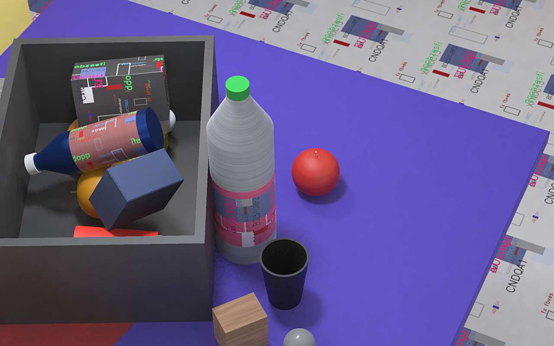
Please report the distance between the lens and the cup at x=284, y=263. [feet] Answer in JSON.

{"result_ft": 5.2}

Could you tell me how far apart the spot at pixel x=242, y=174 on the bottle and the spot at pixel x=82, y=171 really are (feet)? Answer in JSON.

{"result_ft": 0.9}

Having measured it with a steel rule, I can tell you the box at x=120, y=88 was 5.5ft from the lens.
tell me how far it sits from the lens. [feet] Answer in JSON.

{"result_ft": 5.5}

